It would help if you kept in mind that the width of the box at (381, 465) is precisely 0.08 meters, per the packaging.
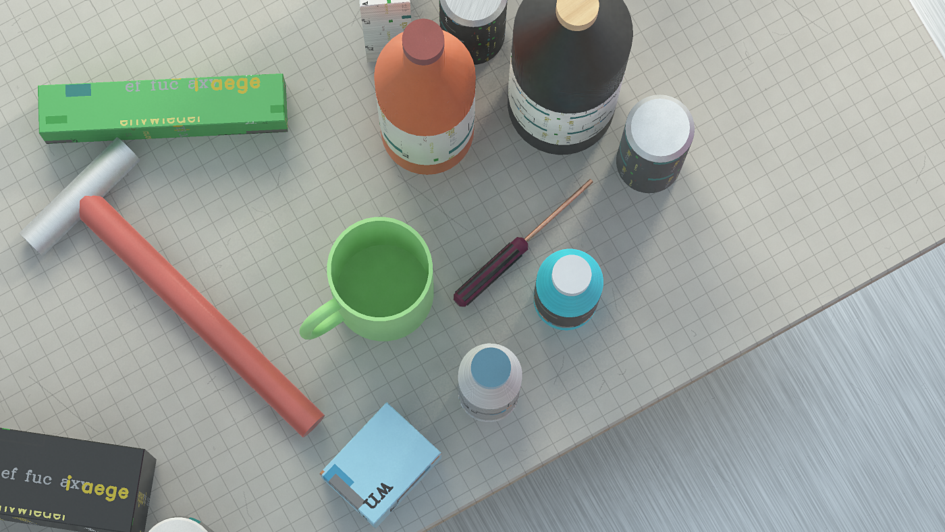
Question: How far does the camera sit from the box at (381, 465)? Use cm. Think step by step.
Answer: True size = 8.0 cm (as stated)
Opposite edges: (347, 501), (415, 428)
Apparent size = sqrt((415 - 347)**2 + (501 - 428)**2) = 100 px
Focal length ~ 2810 px
Depth = focal length * true size / apparent size = 2810 * 8.0 / 100 = 224.8 cm
